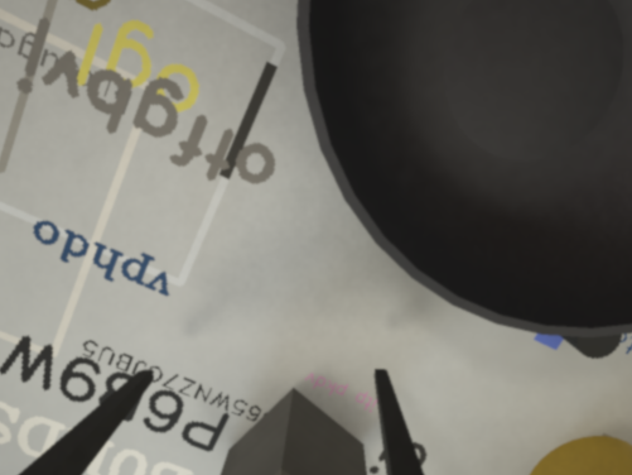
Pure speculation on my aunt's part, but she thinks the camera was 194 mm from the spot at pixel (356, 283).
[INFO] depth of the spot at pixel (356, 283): 154 mm.
